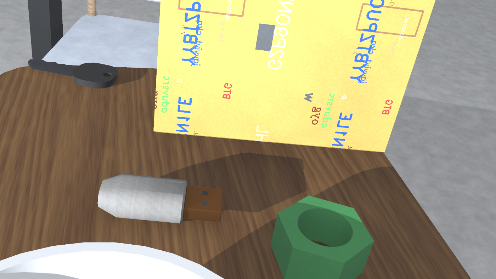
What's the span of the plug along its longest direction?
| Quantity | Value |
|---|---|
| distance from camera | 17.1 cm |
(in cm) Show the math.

Distance = 17.1 cm, as given
Endpoints: (98, 193), (221, 205)
Apparent span = √((221 − 98)² + (205 − 193)²) = 124 px
Focal length ≈ 540 px
True span = distance × apparent span ÷ focal length = 17.1 × 124 ÷ 540 = 3.9 cm
